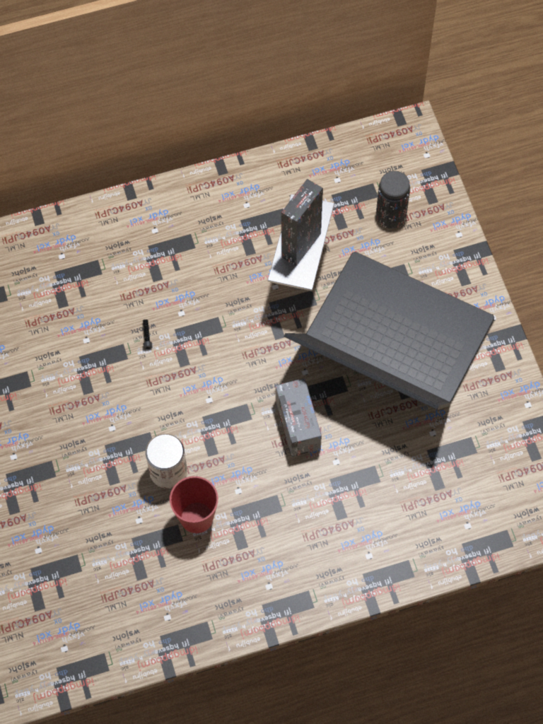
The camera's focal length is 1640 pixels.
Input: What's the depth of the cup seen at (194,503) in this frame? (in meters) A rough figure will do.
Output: About 3.1 metres.
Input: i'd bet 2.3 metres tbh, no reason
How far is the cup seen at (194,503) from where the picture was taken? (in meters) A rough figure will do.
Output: It's about 3.1 metres away.
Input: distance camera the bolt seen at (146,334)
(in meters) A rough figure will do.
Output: Somewhere near 3.3 metres.
